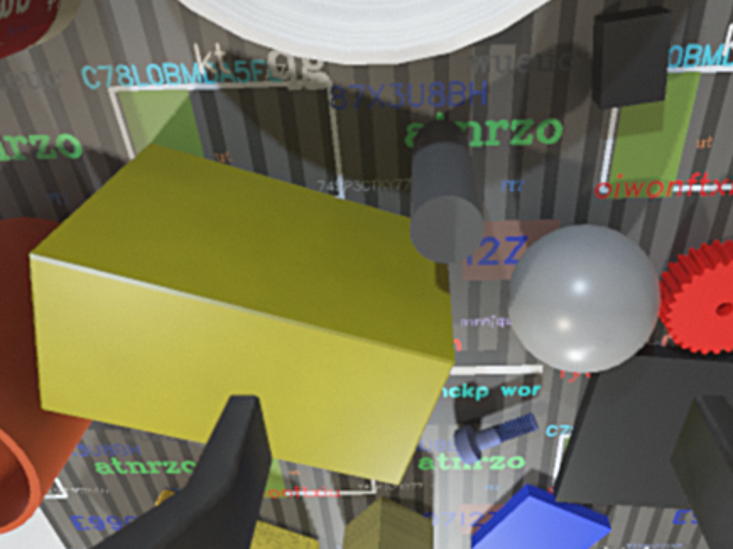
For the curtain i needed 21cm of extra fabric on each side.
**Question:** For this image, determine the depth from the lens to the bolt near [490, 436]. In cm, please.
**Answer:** 28.9cm.

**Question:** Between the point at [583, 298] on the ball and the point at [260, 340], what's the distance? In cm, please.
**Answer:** It comes to 10.8cm.

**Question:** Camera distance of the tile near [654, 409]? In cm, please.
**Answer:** I'd estimate 27.6cm.

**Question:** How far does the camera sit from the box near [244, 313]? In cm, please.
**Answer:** It's 16.8cm away.

